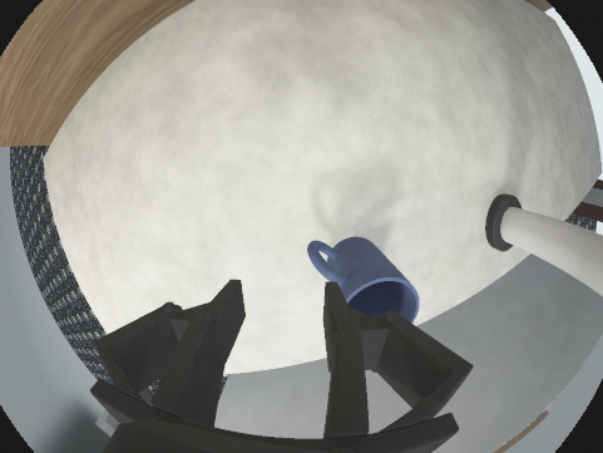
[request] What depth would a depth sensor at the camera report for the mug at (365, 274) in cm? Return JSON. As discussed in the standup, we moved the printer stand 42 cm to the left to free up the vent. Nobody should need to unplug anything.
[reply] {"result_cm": 15.5}
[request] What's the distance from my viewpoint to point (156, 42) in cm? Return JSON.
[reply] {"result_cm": 18.6}
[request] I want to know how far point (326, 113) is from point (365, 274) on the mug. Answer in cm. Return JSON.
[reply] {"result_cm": 17.6}
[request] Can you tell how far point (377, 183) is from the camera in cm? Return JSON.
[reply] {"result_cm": 23.3}
